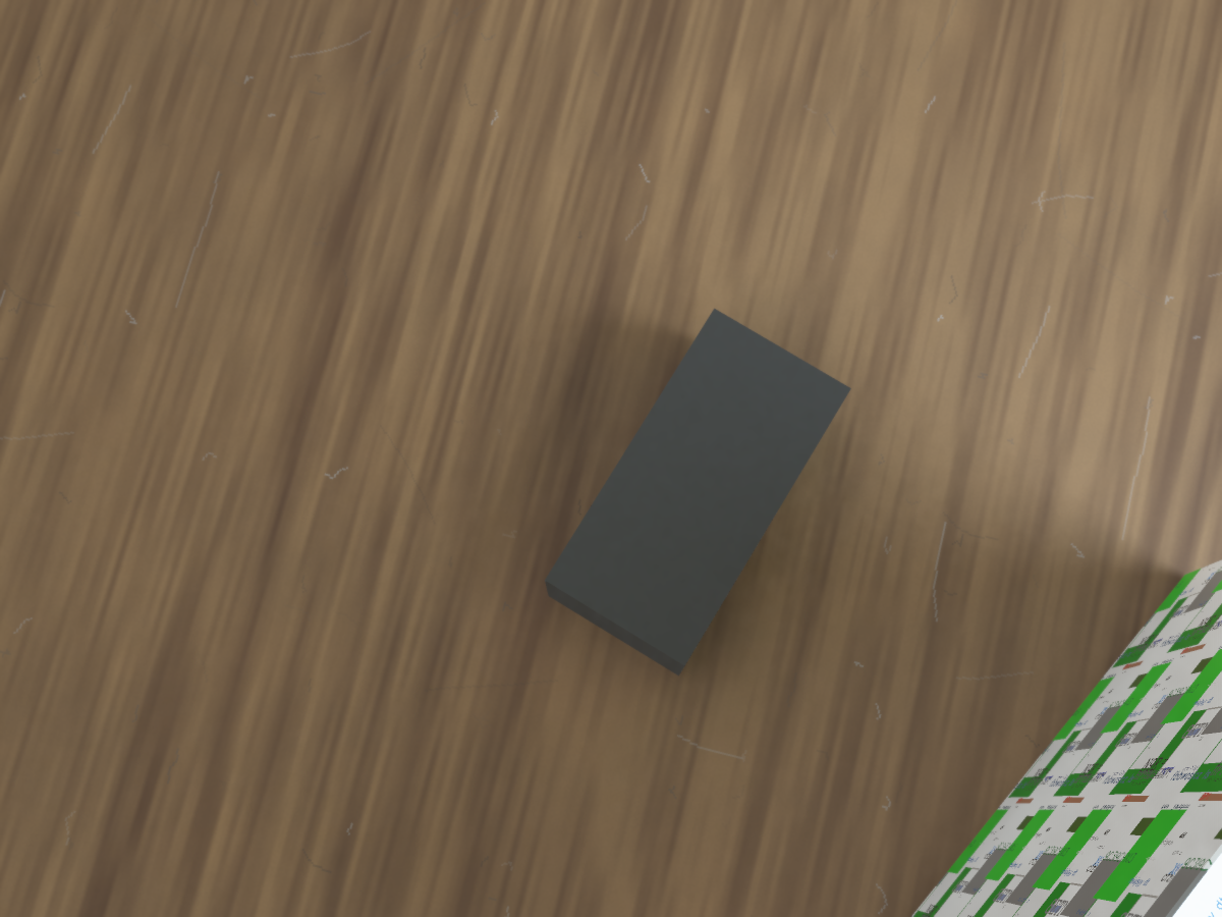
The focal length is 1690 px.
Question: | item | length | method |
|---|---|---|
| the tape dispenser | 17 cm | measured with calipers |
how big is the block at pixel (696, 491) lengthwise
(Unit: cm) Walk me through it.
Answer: Distance from the camera ≈ 51.6 cm
Endpoints: (609, 631), (779, 347)
Span in pixels = √((779 − 609)² + (631 − 347)²) = 331 px
True span = distance from the camera × span in pixels / focal length = 51.6 × 331 / 1690 = 10.1 cm
